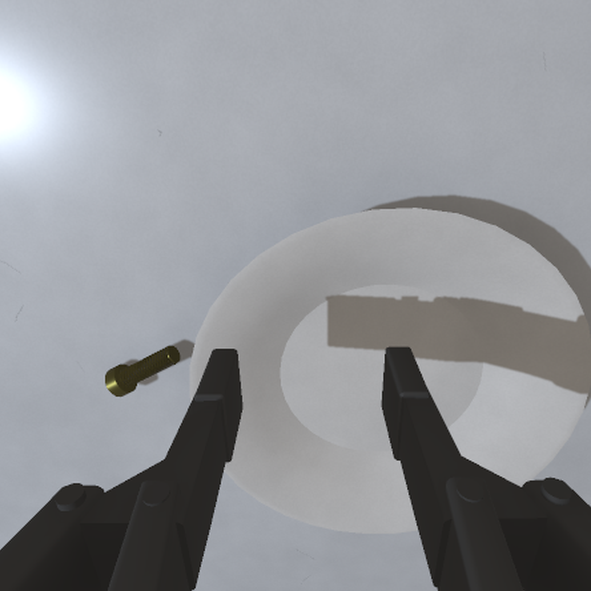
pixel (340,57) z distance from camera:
0.125 m.
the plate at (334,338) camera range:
0.163 m.
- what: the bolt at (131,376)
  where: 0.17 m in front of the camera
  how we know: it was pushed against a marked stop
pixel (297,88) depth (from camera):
0.13 m.
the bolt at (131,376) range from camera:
0.17 m.
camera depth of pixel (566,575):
0.068 m.
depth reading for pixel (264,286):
0.142 m.
